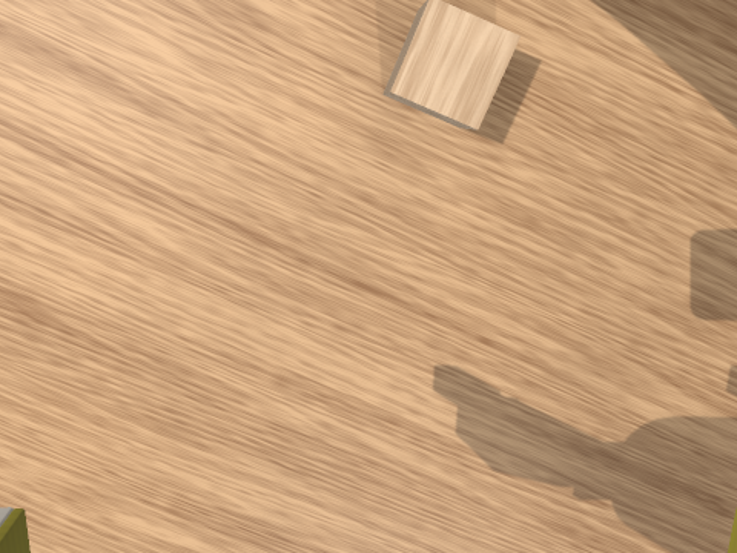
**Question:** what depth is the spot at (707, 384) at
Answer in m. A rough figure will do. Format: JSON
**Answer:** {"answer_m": 0.34}

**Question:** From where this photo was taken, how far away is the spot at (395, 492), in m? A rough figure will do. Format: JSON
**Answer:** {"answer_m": 0.34}

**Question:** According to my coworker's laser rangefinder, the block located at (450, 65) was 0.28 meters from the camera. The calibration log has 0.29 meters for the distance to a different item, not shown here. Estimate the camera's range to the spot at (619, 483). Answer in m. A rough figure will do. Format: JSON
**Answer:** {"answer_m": 0.38}

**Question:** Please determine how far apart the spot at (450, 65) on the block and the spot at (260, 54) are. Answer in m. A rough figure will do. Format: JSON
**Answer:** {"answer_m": 0.09}

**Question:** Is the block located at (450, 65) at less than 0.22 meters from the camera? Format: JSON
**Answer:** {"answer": false}

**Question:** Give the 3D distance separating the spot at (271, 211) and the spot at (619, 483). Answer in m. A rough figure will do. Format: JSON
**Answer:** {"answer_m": 0.24}

